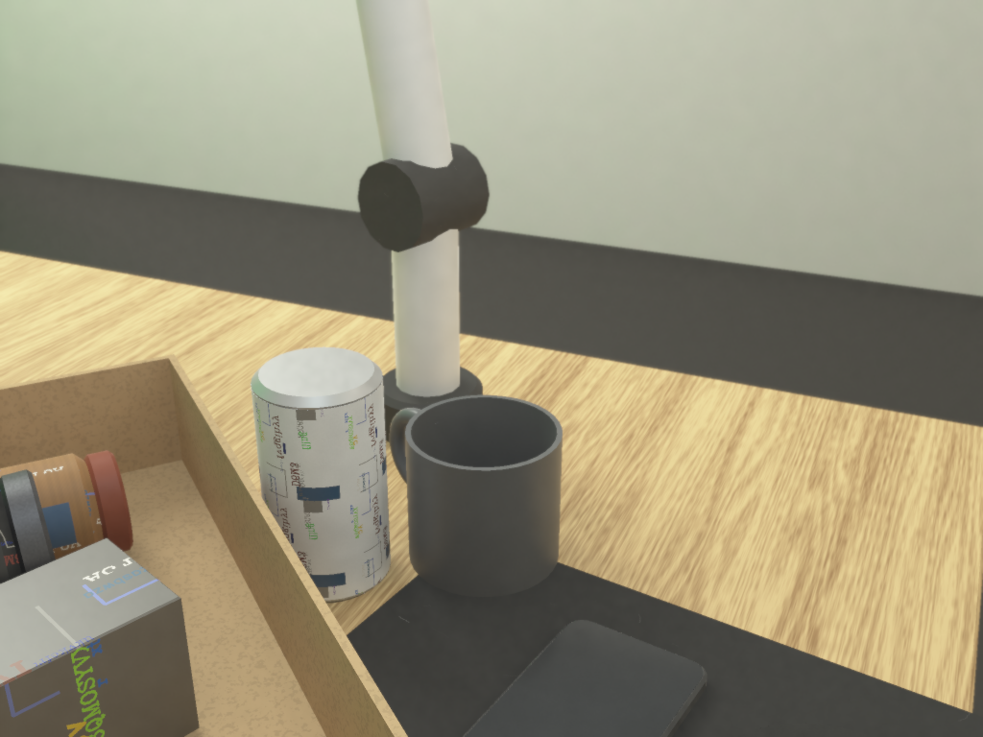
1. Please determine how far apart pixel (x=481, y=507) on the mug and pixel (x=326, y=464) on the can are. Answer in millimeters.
82 mm.
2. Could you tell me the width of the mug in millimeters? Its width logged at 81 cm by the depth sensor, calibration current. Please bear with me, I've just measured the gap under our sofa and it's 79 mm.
That 81 cm doesn't fit this picture. I'd estimate 81 mm.
